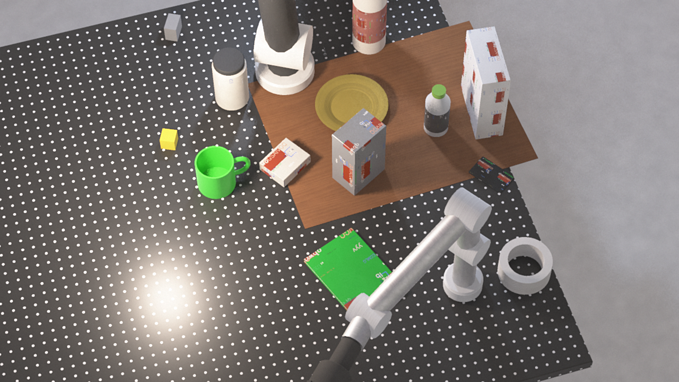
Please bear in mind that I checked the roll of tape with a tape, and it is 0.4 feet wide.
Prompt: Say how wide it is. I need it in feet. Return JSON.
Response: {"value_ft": 0.4}

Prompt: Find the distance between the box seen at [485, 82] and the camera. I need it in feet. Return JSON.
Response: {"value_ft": 12.6}

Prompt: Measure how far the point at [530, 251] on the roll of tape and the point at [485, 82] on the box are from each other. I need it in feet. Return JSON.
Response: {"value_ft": 1.3}

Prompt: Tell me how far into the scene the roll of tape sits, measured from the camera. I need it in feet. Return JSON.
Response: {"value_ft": 12.6}

